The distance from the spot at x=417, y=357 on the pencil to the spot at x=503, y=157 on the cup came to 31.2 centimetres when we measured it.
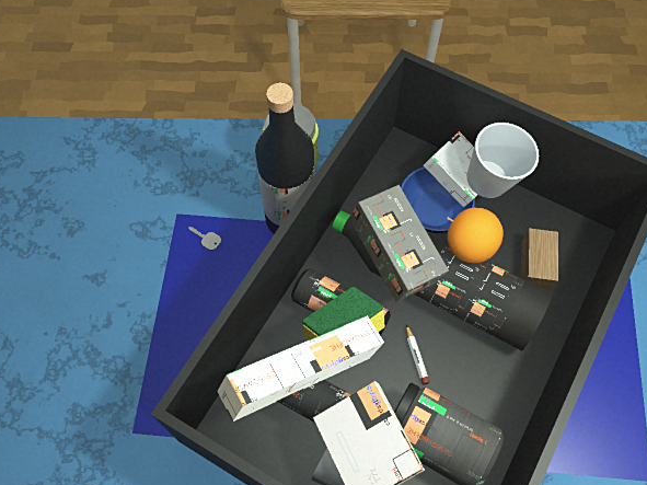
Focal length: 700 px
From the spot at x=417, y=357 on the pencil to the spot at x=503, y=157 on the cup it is 31.2 centimetres.
